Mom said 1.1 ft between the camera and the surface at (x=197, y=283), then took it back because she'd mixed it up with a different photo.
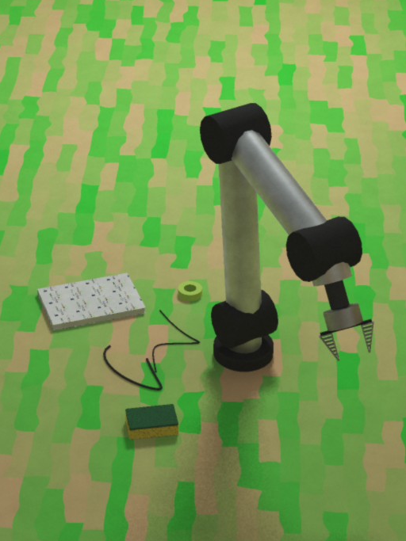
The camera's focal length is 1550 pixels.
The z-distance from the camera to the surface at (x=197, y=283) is 12.9 ft.
